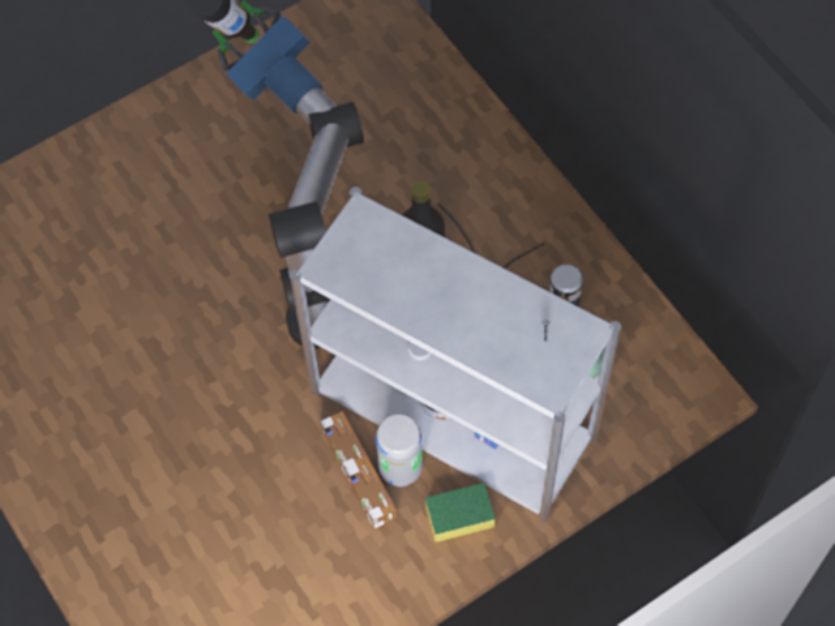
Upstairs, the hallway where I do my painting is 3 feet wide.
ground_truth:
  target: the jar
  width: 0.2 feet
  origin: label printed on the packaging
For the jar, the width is 0.2 feet.
